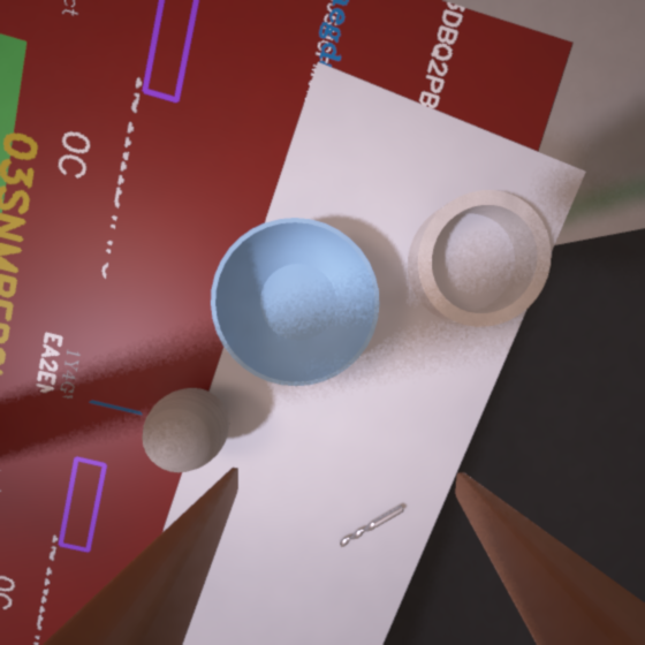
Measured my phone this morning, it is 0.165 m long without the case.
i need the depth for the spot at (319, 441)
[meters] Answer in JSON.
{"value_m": 0.247}
